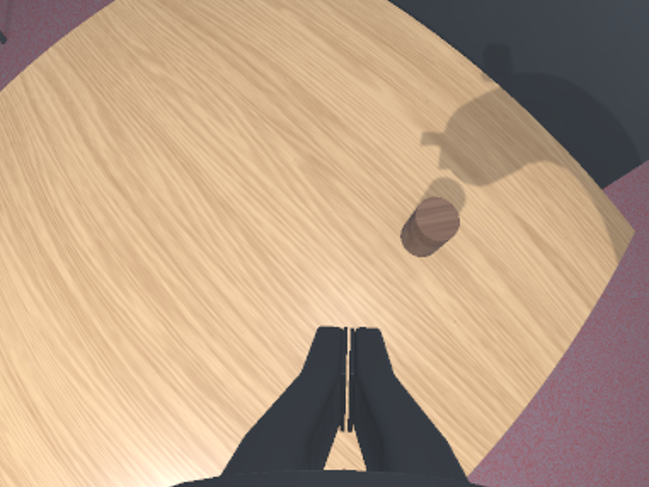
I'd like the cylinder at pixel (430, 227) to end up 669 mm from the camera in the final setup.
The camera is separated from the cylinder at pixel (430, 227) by 307 mm.
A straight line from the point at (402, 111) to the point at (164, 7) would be 365 mm long.
